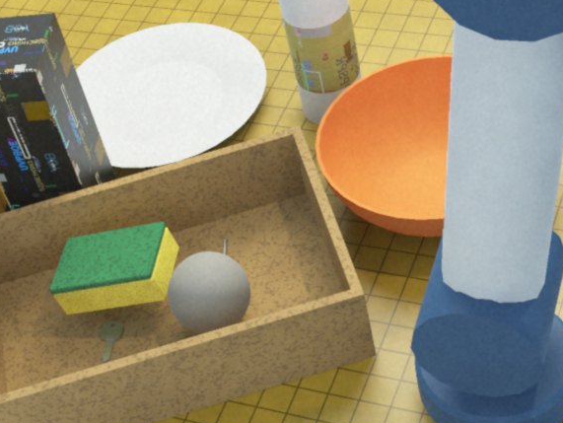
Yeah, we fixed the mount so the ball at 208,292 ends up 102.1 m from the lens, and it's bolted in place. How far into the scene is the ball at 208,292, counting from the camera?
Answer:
About 102.1 cm, going by the photo. Is 102.1 m a typo?
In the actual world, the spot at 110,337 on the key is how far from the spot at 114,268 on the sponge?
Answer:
about 6.6 cm
